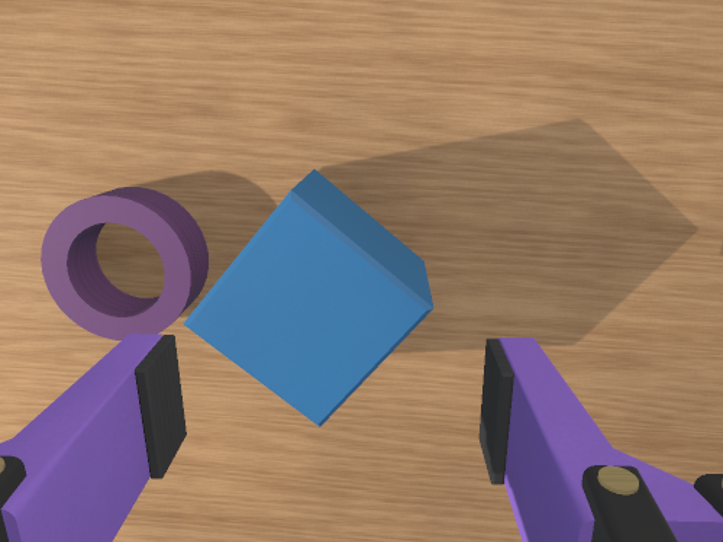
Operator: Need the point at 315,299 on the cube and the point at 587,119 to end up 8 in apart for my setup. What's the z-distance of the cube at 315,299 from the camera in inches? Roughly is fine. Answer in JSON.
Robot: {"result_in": 6}
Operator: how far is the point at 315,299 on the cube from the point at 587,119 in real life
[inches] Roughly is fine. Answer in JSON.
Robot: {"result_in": 4}
